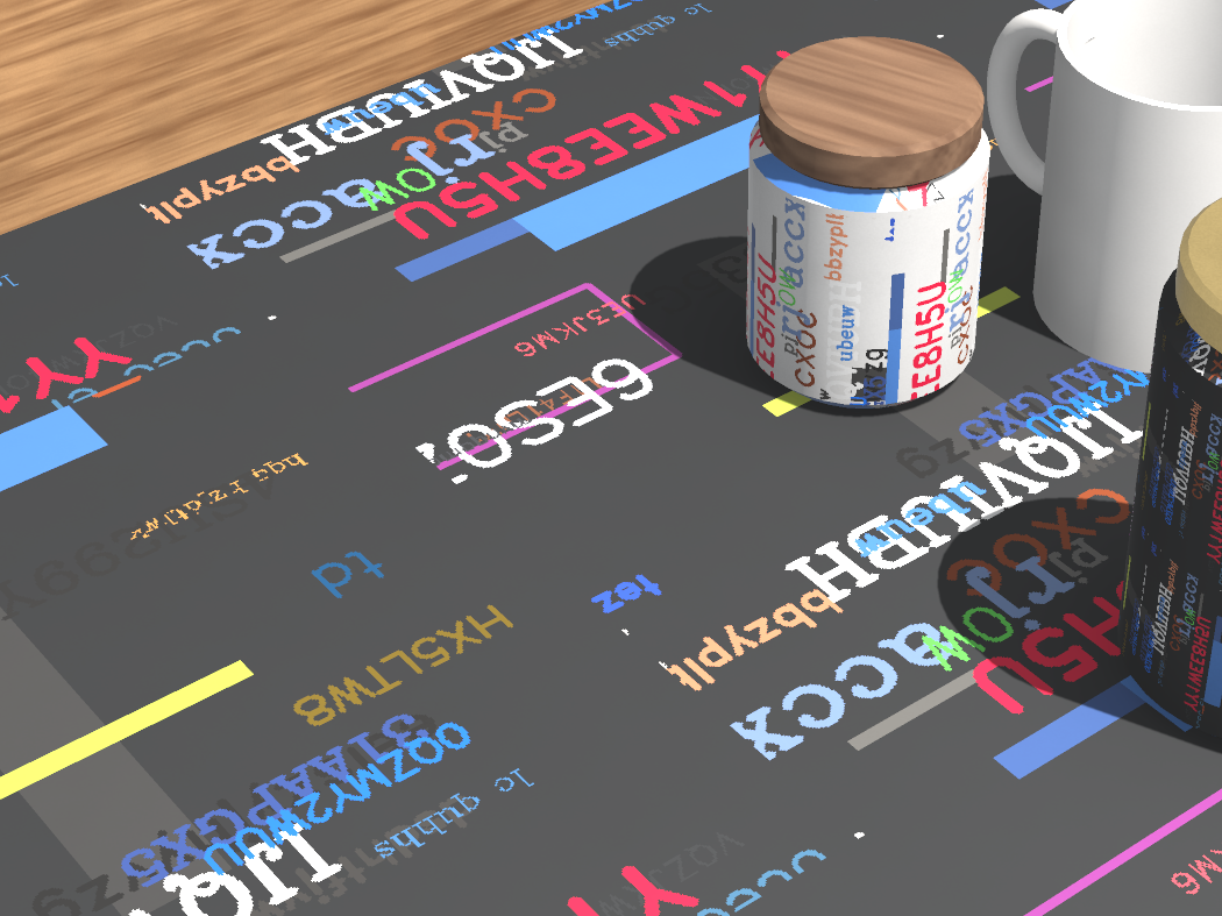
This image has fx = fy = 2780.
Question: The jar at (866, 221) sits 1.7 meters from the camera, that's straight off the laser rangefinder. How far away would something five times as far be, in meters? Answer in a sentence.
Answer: It works out to 8.5 meters.

